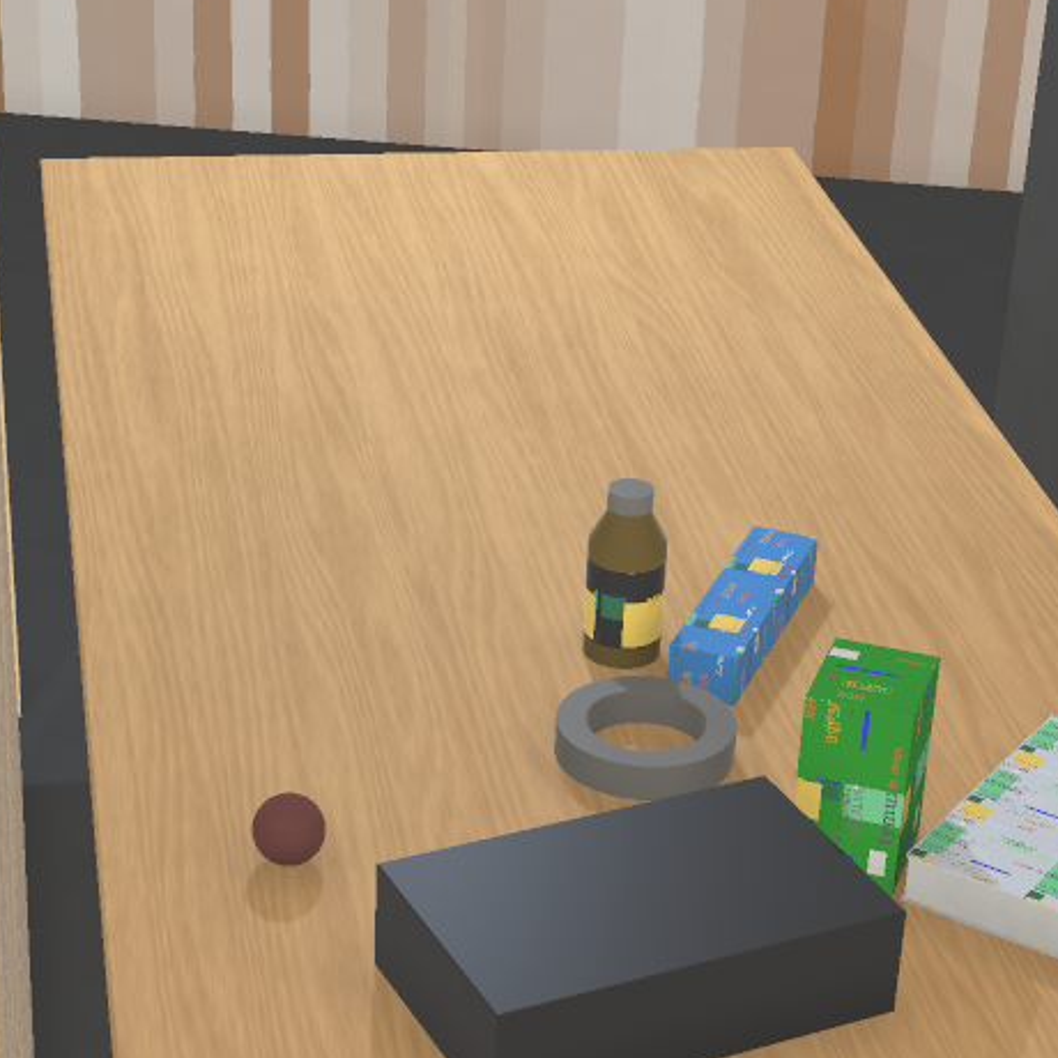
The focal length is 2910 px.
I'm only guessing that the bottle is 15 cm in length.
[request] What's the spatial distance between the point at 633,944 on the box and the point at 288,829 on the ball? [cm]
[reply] Approximately 25 cm.
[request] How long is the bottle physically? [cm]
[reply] Maybe 13 cm.
